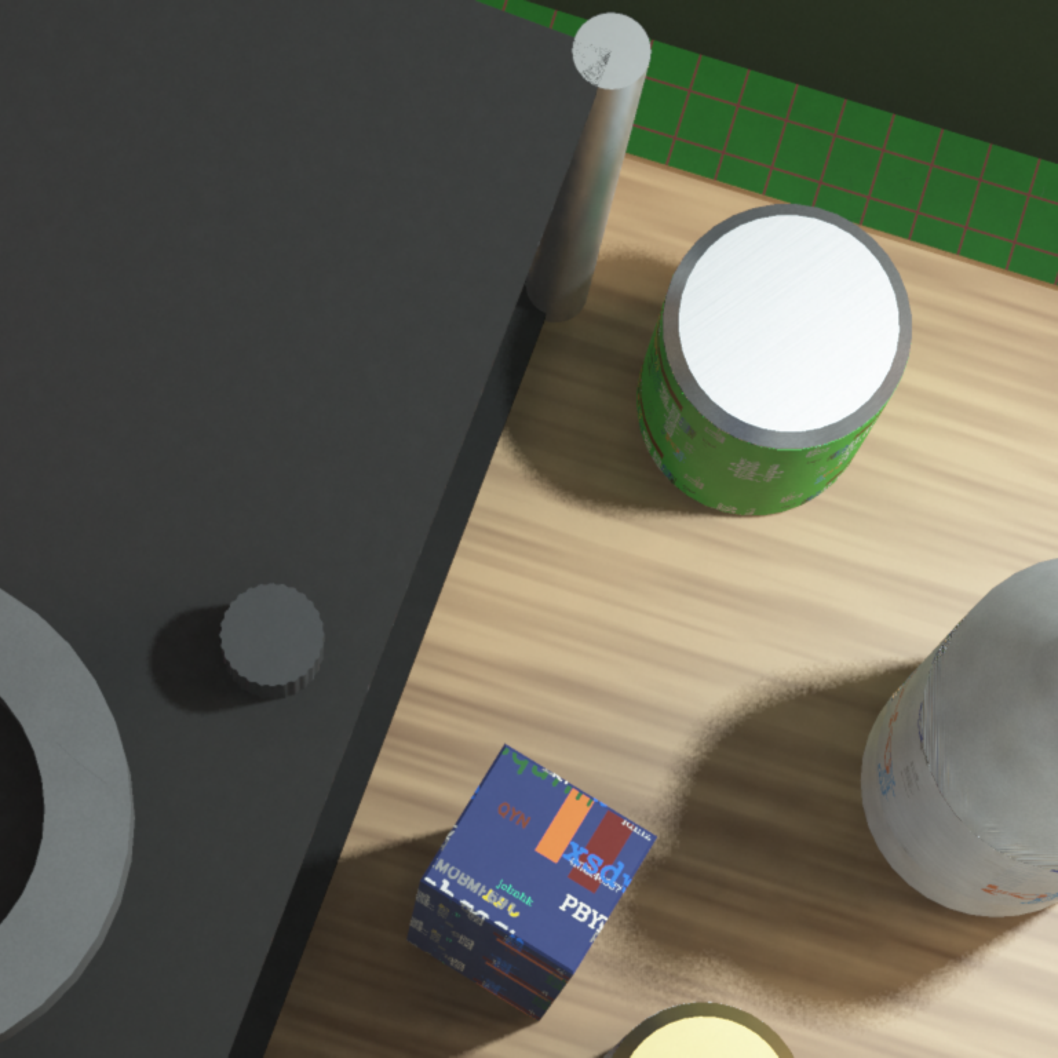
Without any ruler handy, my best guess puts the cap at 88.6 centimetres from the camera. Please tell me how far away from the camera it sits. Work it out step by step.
Actual span ≈ 2.3 cm
Endpoints: (221, 641), (323, 641)
Span in the image = 323 - 221 = 102 px
Focal length ≈ 5180 px
Distance from the camera = focal length · actual span / span in the image = 5180 · 2.3 / 102 = 116.8 cm
